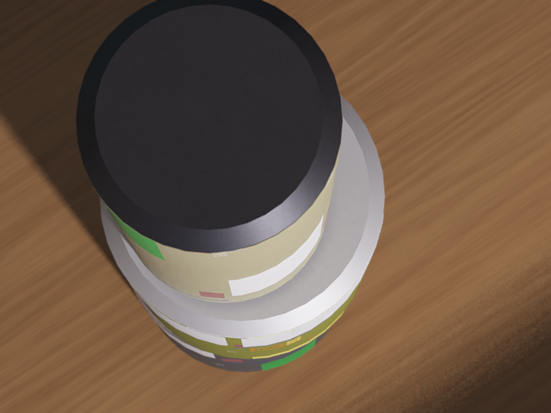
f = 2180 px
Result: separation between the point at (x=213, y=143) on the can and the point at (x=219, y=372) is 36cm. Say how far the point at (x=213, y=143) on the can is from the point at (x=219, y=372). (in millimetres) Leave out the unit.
360
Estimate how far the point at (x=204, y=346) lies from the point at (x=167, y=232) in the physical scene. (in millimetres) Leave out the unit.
209
